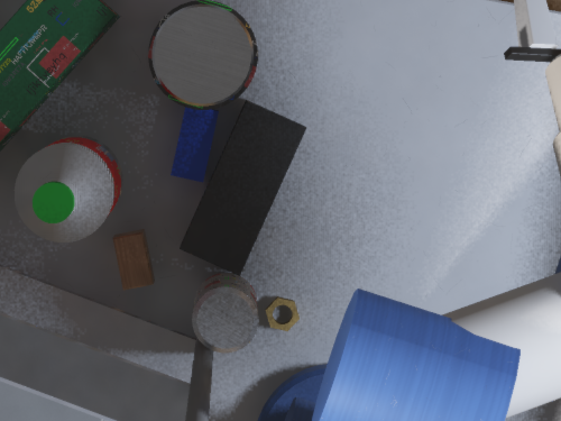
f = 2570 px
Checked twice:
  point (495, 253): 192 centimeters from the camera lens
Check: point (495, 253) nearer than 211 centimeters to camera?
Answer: yep
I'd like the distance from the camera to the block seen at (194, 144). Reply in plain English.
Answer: 189 centimeters.
